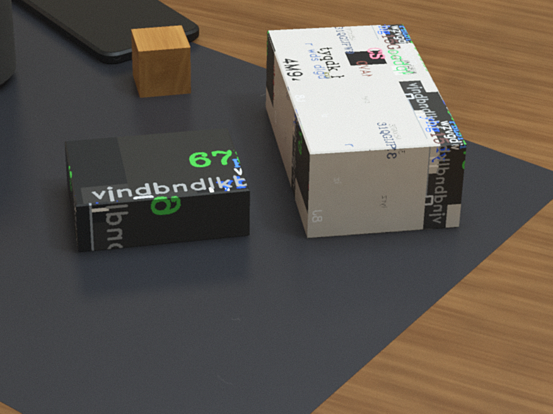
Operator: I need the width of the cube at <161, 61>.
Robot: 0.035m.
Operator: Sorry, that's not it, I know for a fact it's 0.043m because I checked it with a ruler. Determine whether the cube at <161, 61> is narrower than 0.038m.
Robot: No.
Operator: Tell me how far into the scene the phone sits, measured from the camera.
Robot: 1.213m.
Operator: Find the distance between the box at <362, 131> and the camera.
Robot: 0.943m.
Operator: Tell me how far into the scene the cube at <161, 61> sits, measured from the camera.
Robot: 1.093m.
